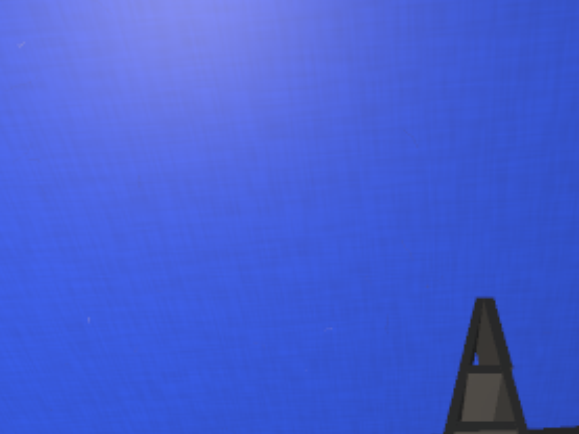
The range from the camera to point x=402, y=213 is 0.294 m.
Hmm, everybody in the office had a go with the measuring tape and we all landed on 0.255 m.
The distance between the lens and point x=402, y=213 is 0.255 m.
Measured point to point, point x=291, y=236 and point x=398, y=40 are 0.104 m apart.
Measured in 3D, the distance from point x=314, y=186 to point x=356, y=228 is 0.029 m.
